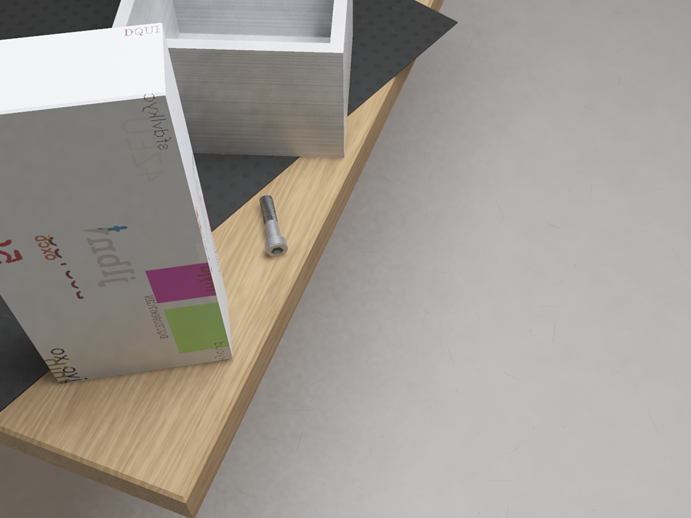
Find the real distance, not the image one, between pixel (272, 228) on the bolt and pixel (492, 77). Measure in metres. Approx. 1.072 meters
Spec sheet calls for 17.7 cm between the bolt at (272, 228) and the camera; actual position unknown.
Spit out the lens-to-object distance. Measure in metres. Approx. 0.449 meters
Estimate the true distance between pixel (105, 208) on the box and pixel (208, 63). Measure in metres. Approx. 0.16 meters
